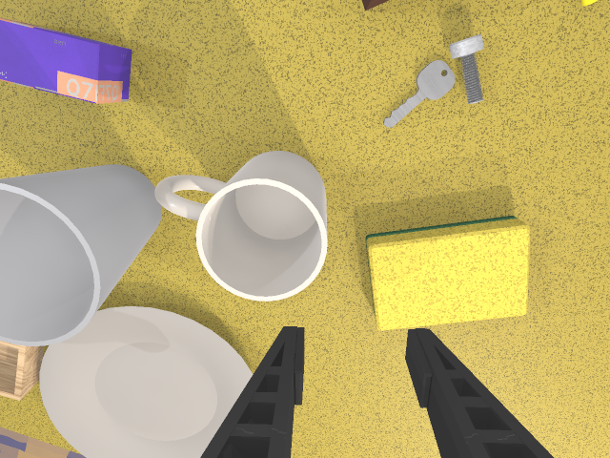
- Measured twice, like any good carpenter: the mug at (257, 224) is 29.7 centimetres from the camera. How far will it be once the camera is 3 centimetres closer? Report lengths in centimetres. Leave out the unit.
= 26.7
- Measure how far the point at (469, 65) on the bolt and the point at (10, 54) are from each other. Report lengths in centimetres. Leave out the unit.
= 27.4
